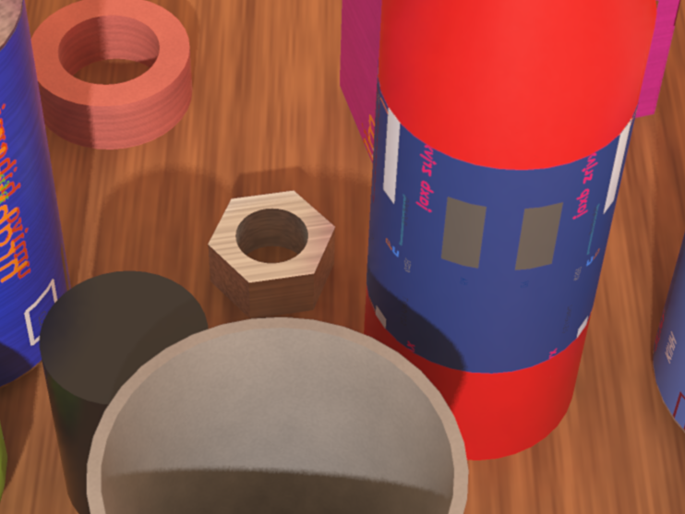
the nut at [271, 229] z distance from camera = 49 centimetres.
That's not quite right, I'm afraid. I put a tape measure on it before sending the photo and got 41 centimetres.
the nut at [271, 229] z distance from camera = 41 centimetres.
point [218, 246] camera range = 40 centimetres.
